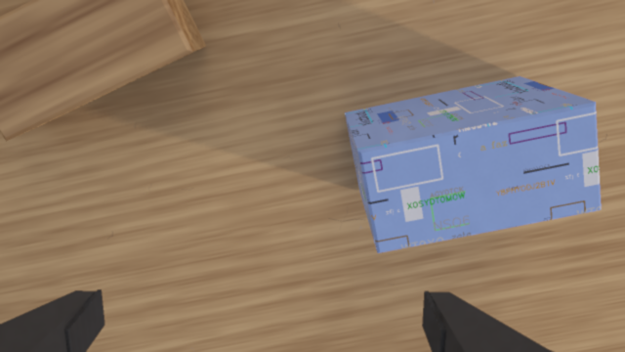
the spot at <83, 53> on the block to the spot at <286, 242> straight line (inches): 4
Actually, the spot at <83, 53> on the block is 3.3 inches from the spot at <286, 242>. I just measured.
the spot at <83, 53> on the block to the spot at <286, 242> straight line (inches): 3.3
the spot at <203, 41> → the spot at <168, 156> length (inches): 1.5
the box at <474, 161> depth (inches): 4.9
